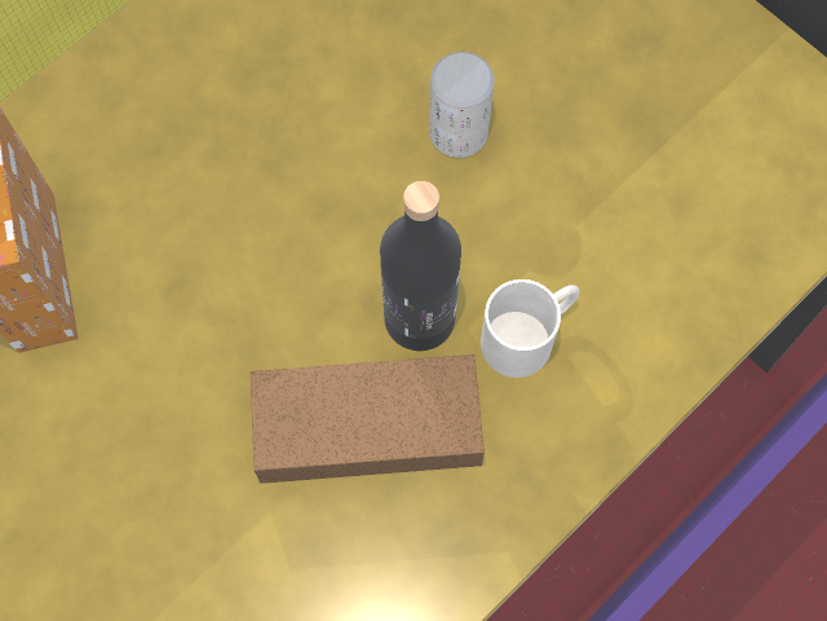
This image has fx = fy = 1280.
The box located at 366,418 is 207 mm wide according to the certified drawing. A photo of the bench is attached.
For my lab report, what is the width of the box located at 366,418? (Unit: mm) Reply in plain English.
Measured across, the box located at 366,418 comes to 207 mm.

